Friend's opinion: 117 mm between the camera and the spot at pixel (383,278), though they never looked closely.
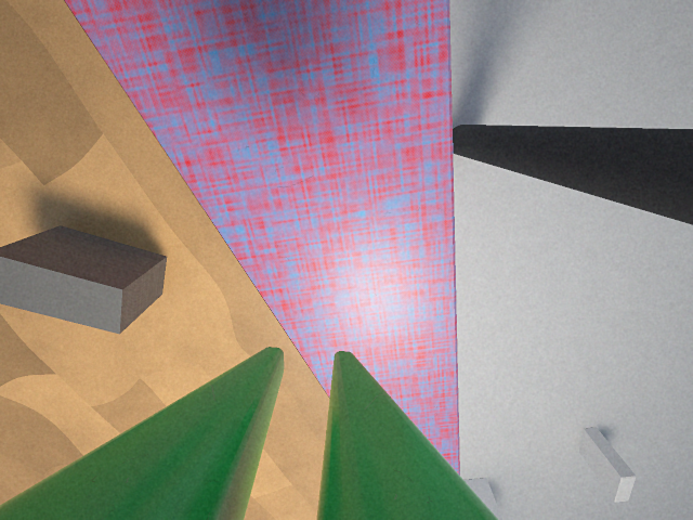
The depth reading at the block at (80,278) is 159 mm.
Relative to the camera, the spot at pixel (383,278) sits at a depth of 208 mm.
